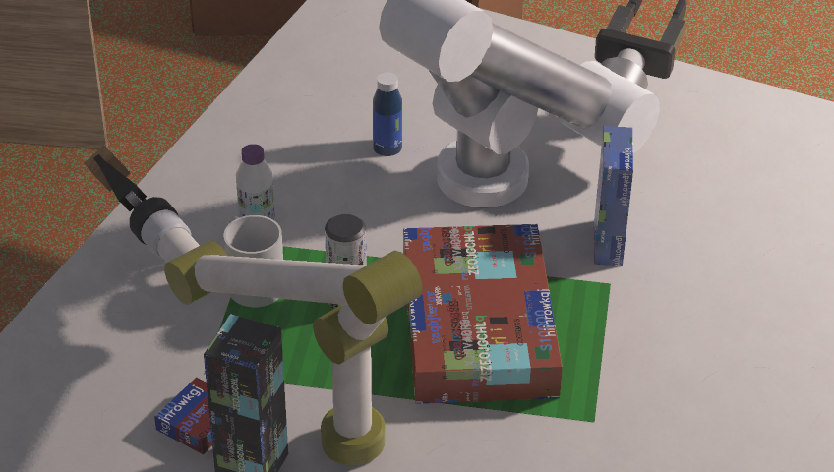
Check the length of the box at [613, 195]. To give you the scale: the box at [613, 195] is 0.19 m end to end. 0.19 m
